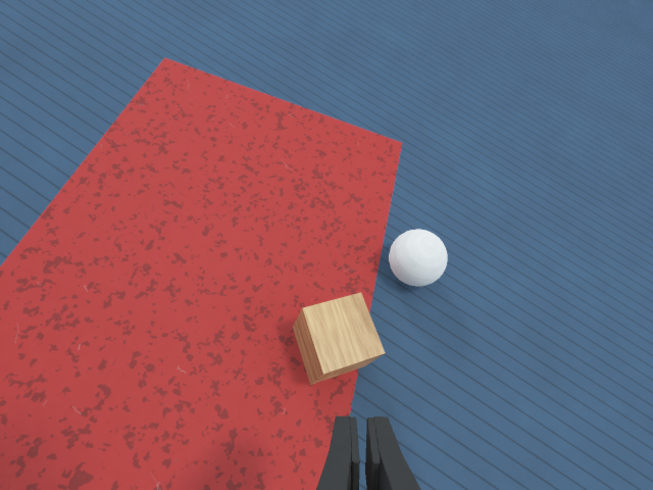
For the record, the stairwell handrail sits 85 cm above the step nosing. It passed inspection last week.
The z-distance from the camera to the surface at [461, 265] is 31.9 cm.
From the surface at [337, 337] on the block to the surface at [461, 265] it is 14.8 cm.
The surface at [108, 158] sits 29.2 cm from the camera.
